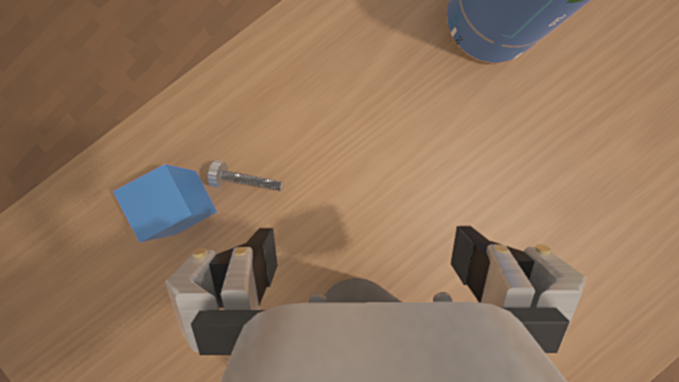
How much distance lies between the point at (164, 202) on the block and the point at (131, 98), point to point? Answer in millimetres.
104
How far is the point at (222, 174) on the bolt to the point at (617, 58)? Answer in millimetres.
321
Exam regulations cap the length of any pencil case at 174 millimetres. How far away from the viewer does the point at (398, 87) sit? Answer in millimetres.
205
